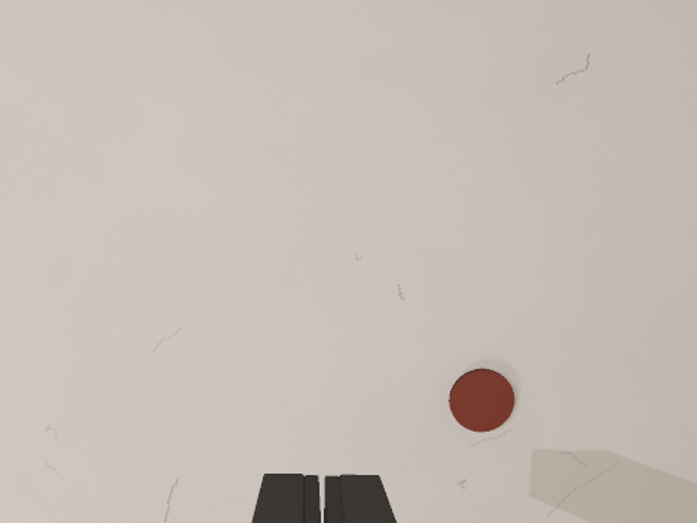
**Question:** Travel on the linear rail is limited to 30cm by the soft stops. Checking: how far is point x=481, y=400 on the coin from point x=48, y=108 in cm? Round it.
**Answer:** 15

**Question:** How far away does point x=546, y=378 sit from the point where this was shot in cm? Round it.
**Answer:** 20

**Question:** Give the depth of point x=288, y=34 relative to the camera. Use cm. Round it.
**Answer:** 18

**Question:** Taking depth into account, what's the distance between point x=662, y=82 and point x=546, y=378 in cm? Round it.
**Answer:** 9

